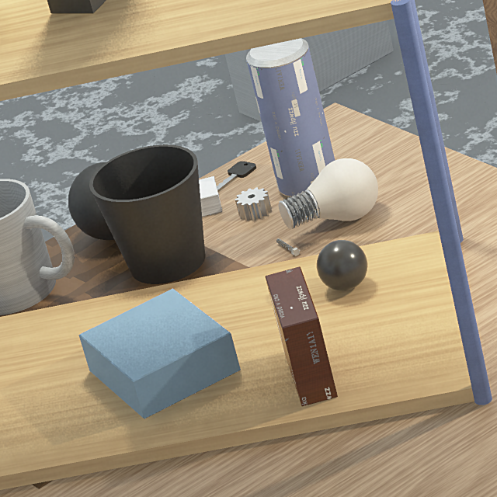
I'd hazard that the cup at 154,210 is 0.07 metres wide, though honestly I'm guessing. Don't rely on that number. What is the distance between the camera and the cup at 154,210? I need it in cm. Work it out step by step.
Physical size ≈ 7.9 cm
Opposite edges: (113, 234), (199, 193)
Size in the image = √((199 − 113)² + (234 − 193)²) = 95 px
Focal length ≈ 2460 px
Distance from the camera = focal length × physical size / size in the image = 2460 × 7.9 / 95 = 204.6 cm
